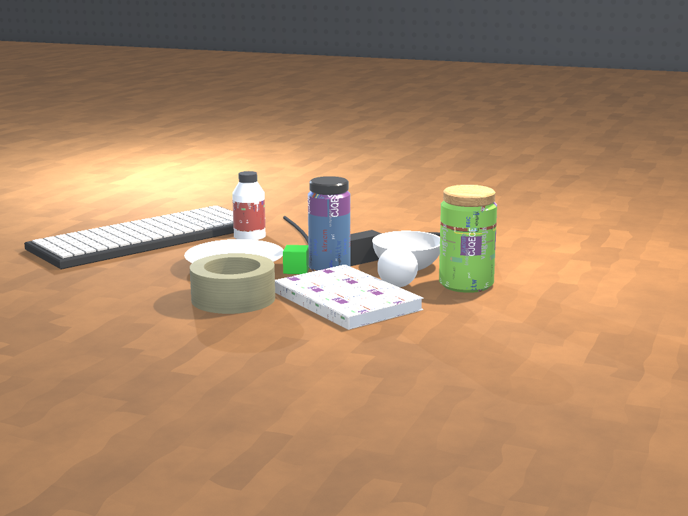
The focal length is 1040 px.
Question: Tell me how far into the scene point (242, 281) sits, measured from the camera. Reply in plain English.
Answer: Around 134.9 cm.

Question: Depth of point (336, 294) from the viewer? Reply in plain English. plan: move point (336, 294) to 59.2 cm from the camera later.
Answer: Maybe 137.9 cm.

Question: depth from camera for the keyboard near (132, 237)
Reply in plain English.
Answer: The camera is 164.1 cm from the keyboard near (132, 237).

